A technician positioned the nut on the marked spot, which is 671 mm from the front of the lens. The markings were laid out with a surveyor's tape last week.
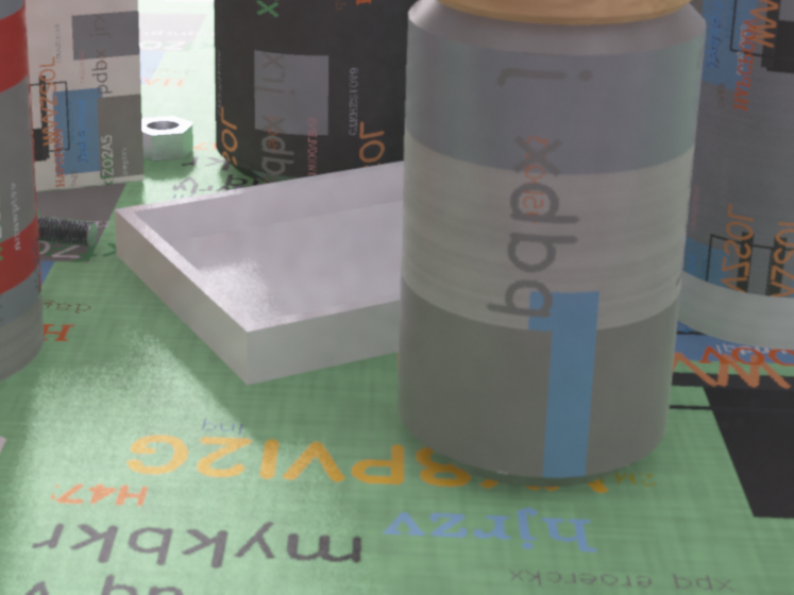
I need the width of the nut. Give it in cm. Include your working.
Distance ≈ 67.1 cm (given)
Edges: (142, 139), (192, 139)
Apparent size = 192 - 142 = 50 px
Focal length ≈ 1560 px
Physical size = distance × apparent size / focal length = 67.1 × 50 / 1560 = 2.2 cm
